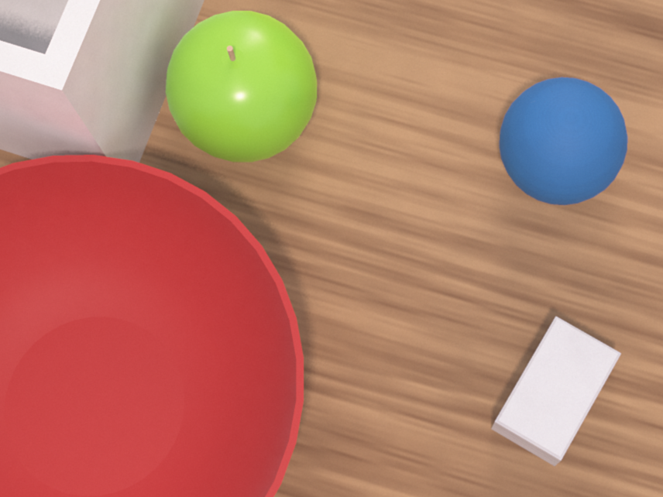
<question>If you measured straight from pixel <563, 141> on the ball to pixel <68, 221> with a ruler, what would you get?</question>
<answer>22 cm</answer>
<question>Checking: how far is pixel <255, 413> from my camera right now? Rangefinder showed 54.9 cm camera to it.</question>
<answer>54.9 cm</answer>
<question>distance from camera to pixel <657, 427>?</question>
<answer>56 cm</answer>
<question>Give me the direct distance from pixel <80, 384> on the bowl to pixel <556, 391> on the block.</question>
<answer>21 cm</answer>
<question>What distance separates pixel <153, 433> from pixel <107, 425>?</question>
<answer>2.1 cm</answer>
